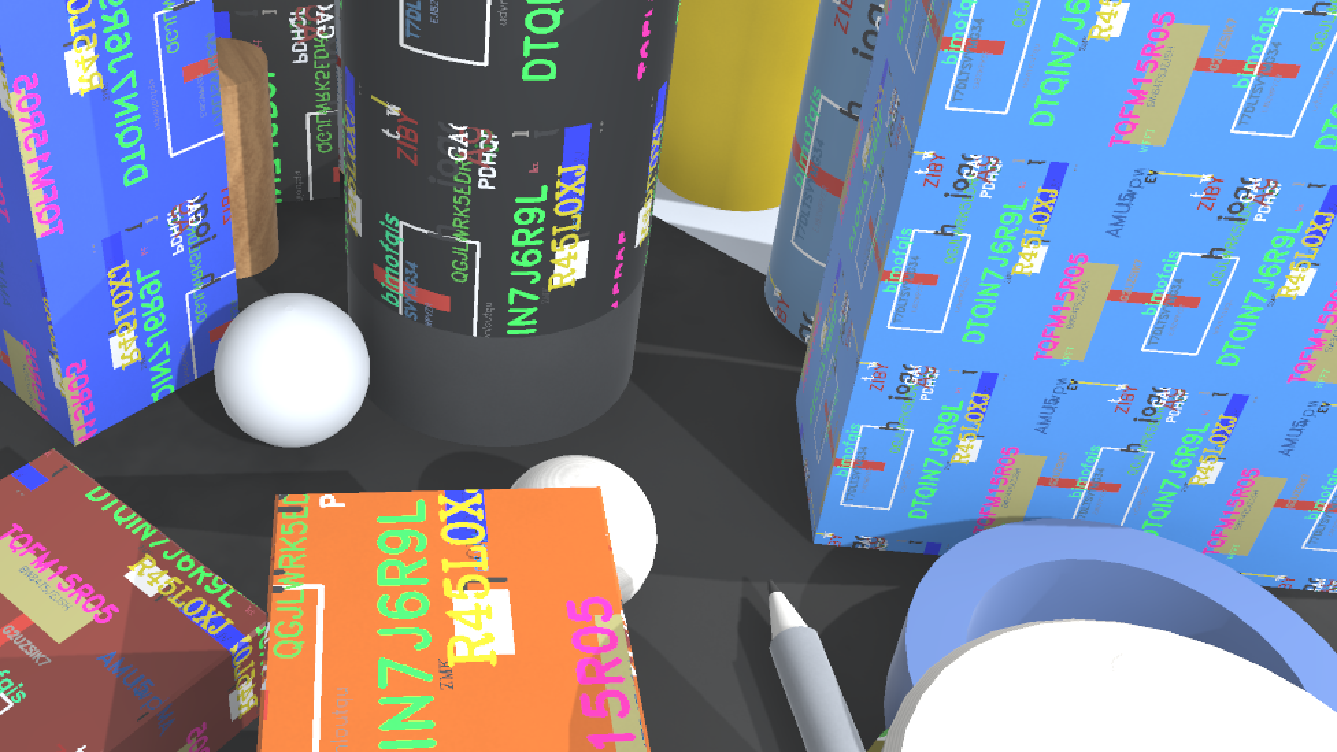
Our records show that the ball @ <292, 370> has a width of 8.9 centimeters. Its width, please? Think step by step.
Actual span = 8.9 cm (your figure)
Answer: 8.9 cm
